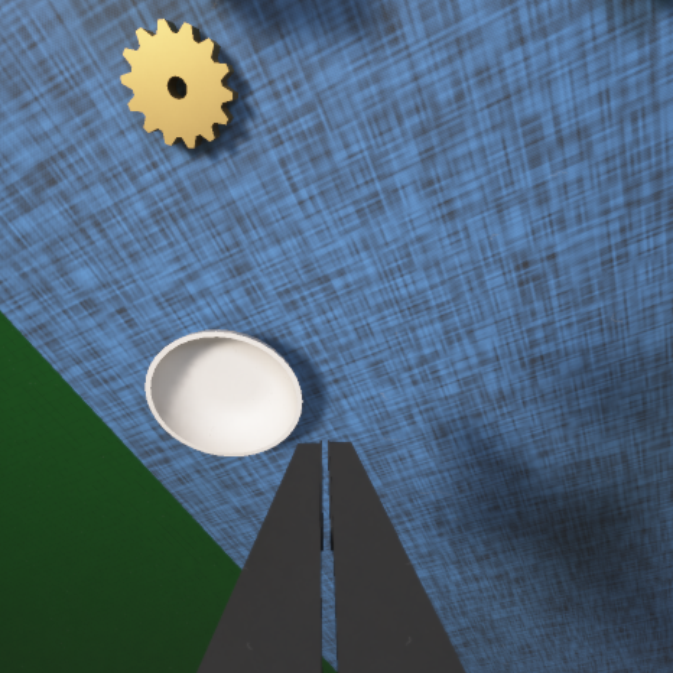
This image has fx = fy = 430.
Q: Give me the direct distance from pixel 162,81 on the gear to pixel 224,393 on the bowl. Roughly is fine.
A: 17 cm or so.
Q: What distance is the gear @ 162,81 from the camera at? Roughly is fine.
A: About 18 cm.
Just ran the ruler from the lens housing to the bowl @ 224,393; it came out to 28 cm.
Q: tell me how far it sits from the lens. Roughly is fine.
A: 28 cm.
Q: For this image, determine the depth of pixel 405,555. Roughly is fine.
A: The camera is 10 cm from pixel 405,555.
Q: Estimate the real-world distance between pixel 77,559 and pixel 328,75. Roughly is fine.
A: It comes to 180 cm.
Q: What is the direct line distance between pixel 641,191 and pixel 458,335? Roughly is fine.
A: It comes to 12 cm.
